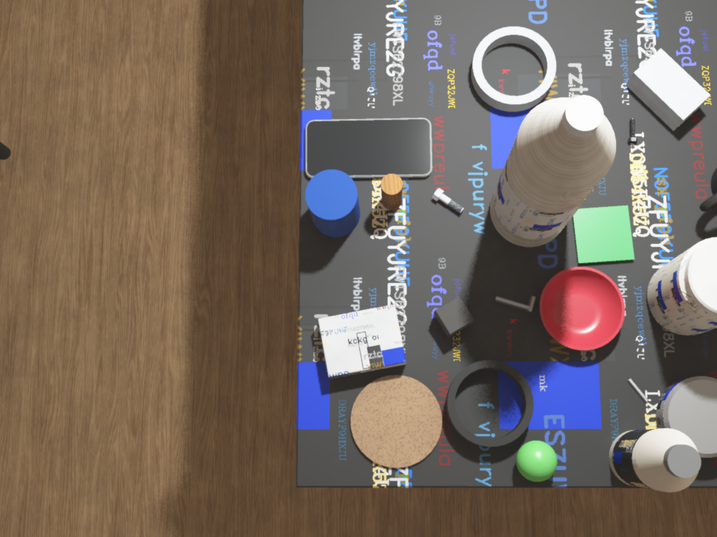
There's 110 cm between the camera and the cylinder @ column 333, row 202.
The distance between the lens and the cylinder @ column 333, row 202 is 110 cm.
